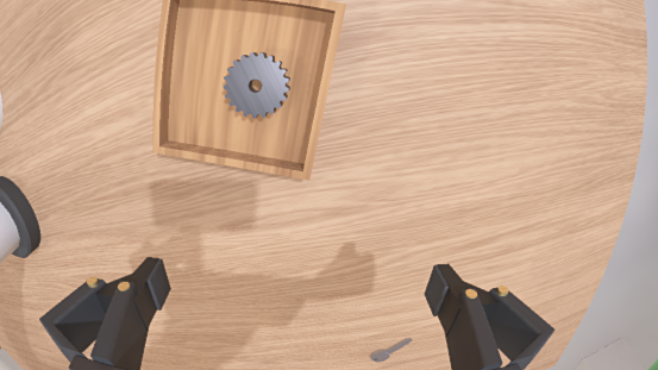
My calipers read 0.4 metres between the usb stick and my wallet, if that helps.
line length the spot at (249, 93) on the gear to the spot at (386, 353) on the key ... 0.26 metres.
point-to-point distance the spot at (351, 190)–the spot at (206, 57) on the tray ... 0.12 metres.
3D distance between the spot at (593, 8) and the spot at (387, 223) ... 0.23 metres.
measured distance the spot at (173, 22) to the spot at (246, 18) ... 0.04 metres.
